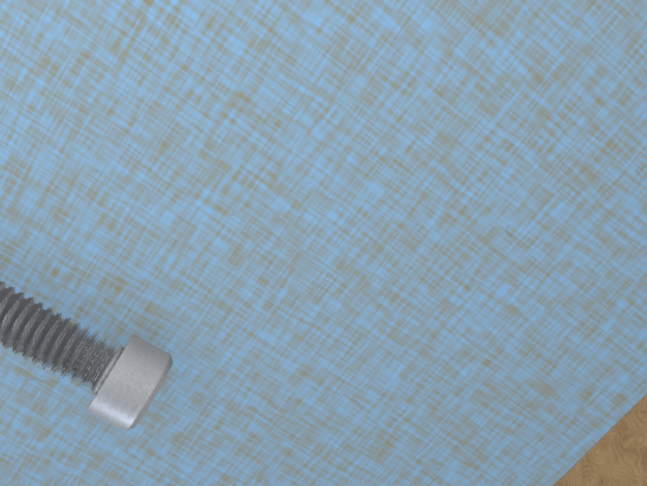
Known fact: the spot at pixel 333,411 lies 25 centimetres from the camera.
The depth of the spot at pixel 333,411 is 25 centimetres.
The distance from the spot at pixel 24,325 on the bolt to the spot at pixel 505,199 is 17 centimetres.
